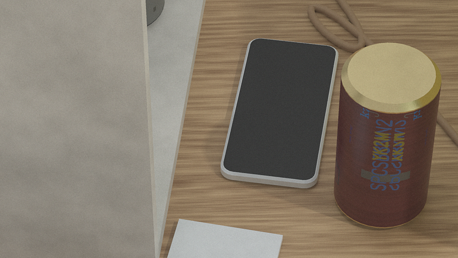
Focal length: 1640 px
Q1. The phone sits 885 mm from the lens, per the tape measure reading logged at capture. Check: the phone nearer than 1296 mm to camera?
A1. Yes

